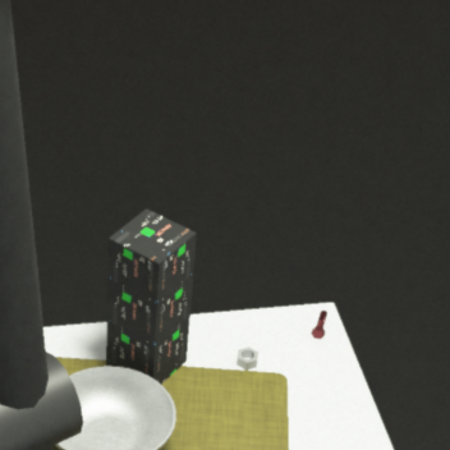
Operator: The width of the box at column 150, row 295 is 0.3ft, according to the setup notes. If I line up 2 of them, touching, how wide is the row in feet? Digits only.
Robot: 0.6
